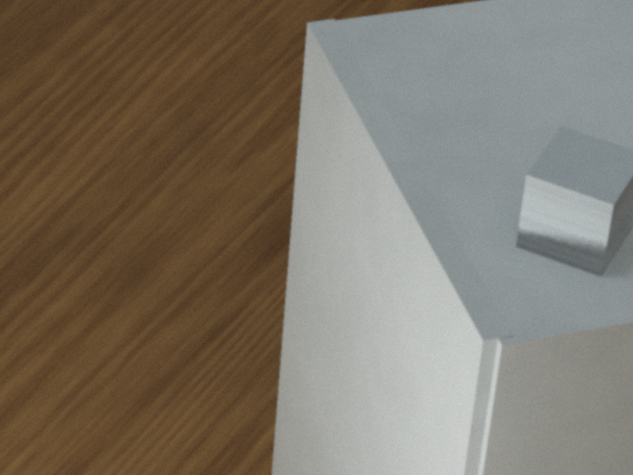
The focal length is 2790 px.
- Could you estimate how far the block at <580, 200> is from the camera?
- Its depth is about 101 cm.
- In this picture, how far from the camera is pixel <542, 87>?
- About 111.5 cm.
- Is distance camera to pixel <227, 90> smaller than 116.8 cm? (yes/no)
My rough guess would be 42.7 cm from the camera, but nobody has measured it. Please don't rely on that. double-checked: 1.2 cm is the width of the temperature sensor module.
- no
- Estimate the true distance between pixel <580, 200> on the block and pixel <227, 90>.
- The distance is about 68.2 cm.
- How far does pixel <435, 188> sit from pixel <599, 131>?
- About 7.8 cm, straight-line.
